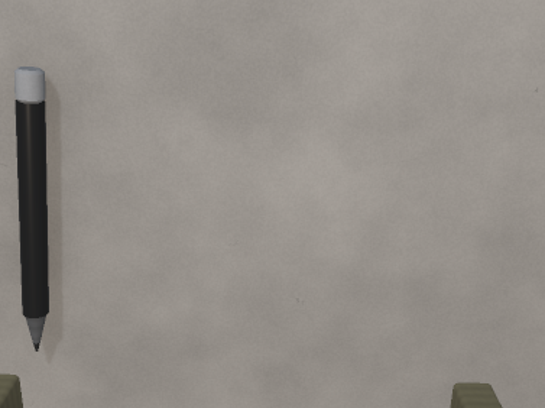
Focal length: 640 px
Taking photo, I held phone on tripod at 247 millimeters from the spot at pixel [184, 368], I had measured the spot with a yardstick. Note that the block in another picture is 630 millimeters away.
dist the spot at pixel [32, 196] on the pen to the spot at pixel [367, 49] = 119 millimeters
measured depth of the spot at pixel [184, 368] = 247 millimeters
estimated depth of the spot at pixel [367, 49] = 205 millimeters
